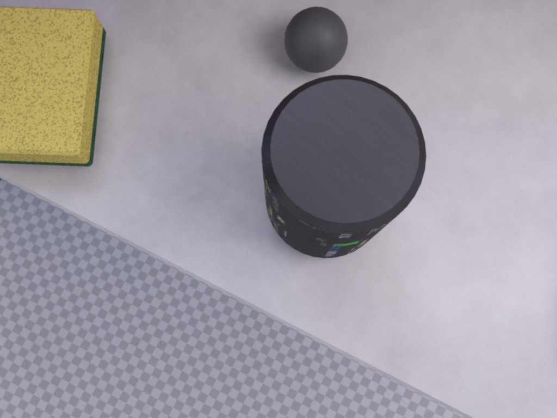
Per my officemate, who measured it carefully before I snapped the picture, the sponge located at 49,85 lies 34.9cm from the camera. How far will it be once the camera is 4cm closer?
30.9cm

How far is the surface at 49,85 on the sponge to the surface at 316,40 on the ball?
Approx. 16.3cm

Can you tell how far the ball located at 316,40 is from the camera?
Approx. 34.4cm

